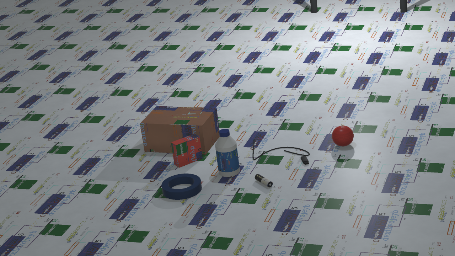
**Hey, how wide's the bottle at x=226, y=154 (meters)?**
0.06m

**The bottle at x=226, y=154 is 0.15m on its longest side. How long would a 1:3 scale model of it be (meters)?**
0.05m

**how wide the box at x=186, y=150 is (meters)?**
0.1m

